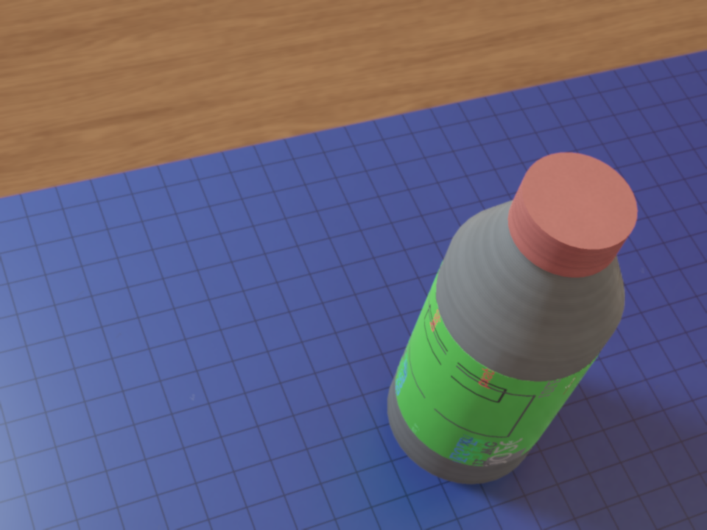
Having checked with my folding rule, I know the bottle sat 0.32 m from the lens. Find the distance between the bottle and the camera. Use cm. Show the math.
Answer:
Depth ≈ 32.0 cm (as stated)
No estimate is needed, so the answer is 32.0 cm.
